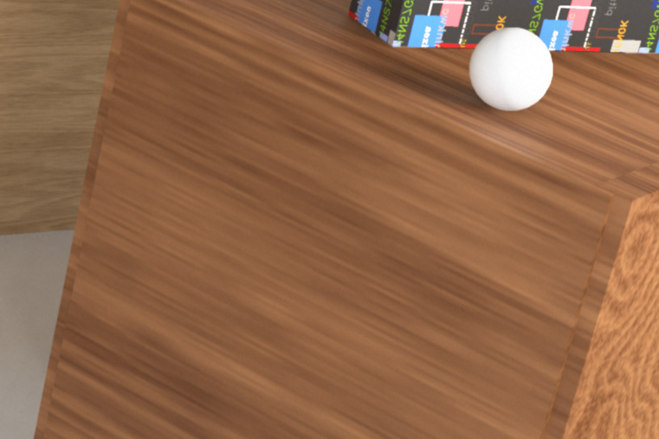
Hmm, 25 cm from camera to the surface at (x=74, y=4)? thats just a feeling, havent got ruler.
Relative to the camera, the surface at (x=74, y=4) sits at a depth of 416.1 cm.
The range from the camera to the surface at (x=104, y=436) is 119.6 cm.
